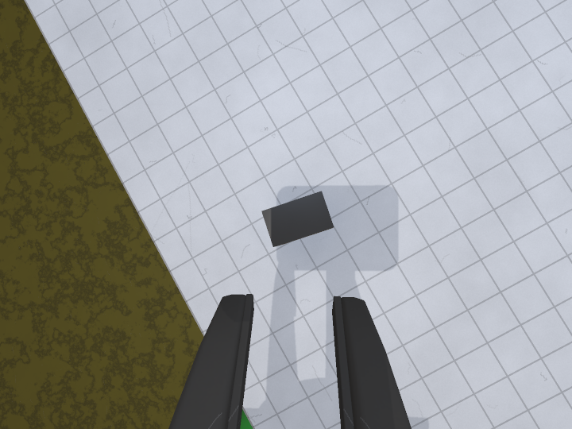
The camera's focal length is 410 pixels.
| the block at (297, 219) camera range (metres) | 0.254 |
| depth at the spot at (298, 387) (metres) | 0.284 |
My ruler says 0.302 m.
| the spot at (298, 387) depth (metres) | 0.302 |
